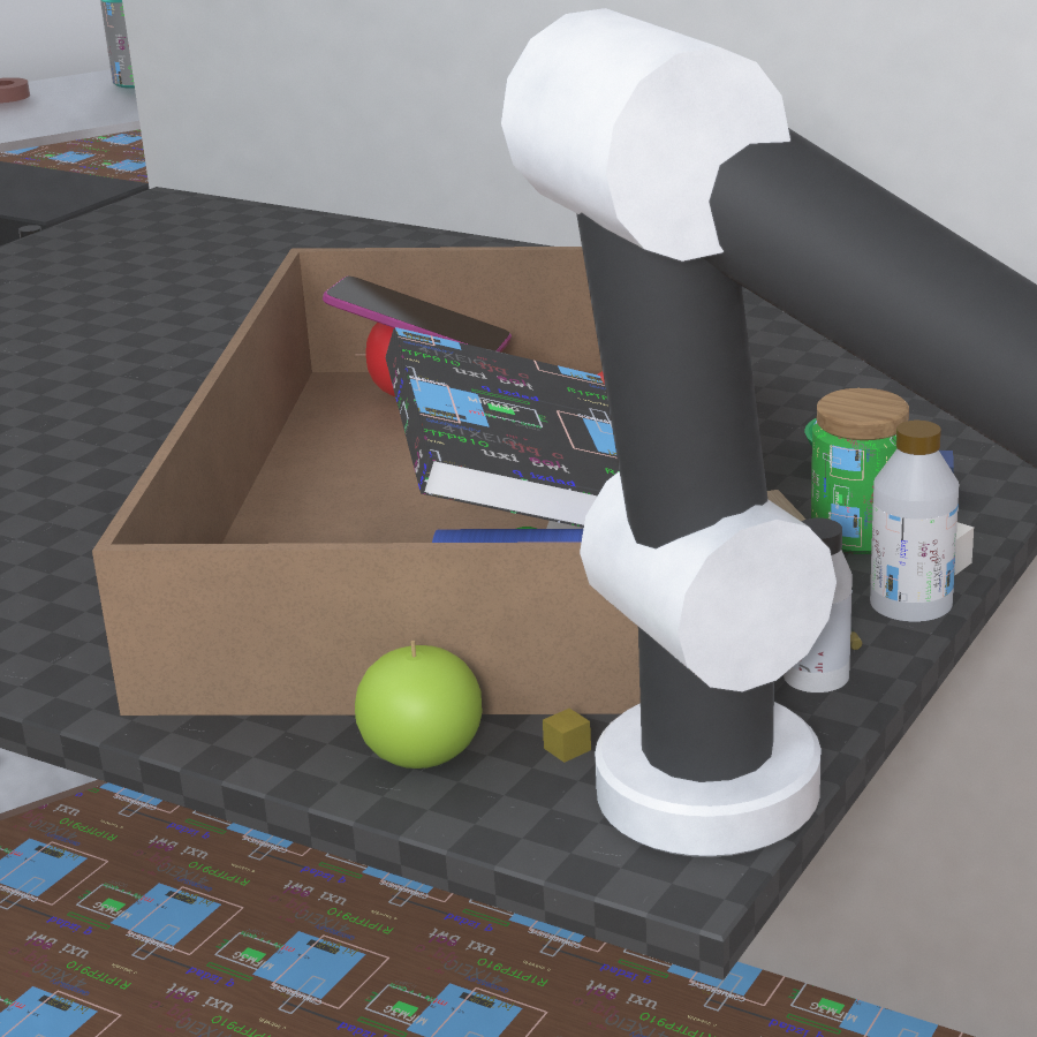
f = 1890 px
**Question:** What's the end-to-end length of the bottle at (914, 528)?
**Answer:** around 5.6 in

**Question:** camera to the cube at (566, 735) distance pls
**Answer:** around 45.8 in

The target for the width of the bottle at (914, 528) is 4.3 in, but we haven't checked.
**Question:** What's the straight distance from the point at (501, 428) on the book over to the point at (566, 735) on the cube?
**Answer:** around 9.6 in

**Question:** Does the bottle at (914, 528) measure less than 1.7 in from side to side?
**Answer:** nope

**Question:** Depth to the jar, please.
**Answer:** around 54.2 in

